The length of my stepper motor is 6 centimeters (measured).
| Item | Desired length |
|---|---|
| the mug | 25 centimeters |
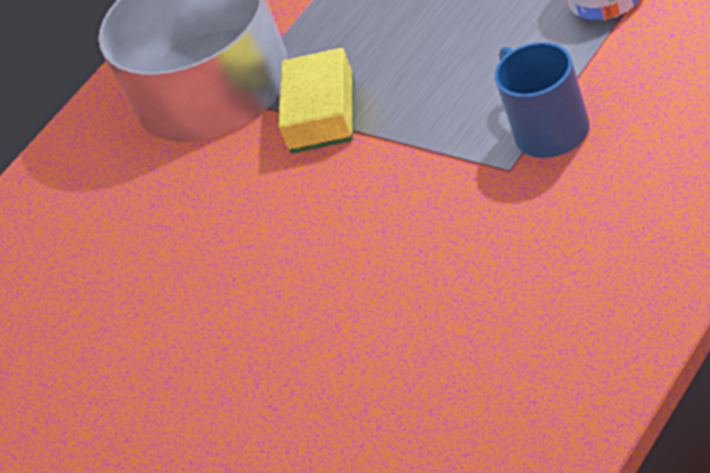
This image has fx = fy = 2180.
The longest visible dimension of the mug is 11 centimeters.
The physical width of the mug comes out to 7 centimeters.
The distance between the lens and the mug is 198 centimeters.
